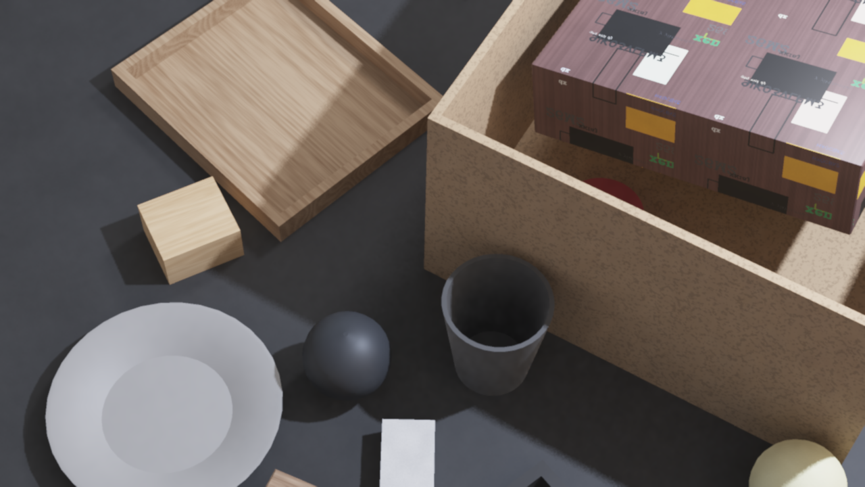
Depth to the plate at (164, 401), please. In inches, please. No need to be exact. Approx. 39 in
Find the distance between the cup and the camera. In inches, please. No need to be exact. Approx. 40 in
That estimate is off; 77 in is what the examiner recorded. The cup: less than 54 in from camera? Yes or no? No
